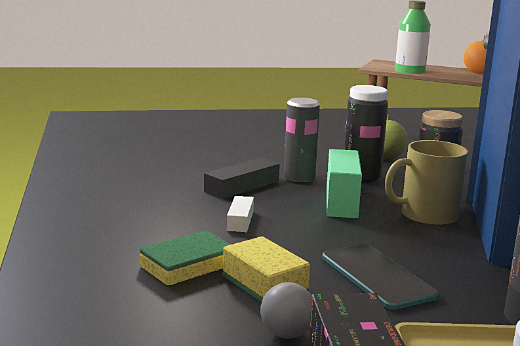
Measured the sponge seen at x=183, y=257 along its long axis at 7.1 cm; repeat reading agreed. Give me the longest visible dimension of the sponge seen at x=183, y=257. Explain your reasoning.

Actual size ≈ 7.1 cm, as given
There's nothing to calculate: the length is 7.1 cm.
